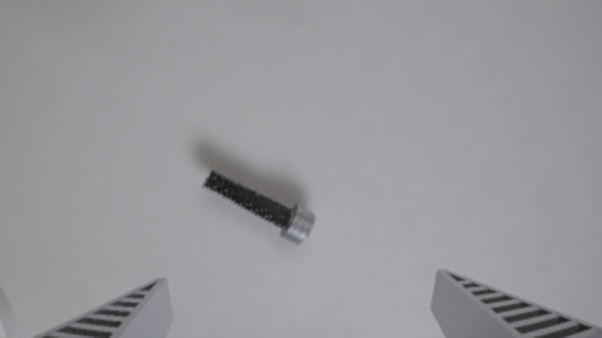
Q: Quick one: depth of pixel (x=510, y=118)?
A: Roughly 187 mm
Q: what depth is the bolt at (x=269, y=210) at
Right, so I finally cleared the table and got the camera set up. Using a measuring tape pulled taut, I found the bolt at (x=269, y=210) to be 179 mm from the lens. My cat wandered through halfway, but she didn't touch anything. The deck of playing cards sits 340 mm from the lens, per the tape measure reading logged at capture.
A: 179 mm
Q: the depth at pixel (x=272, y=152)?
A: Roughly 186 mm
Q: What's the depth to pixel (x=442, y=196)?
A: Roughly 199 mm
